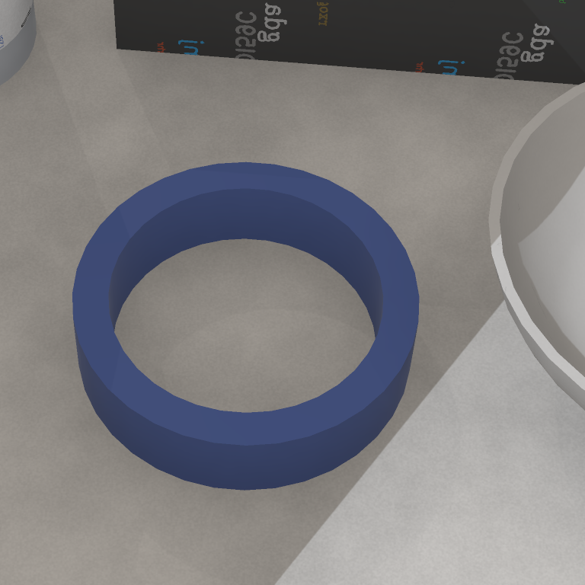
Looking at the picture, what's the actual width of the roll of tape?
Approximately 9.3 centimetres.
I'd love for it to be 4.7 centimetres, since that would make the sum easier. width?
Probably around 9.3 centimetres.
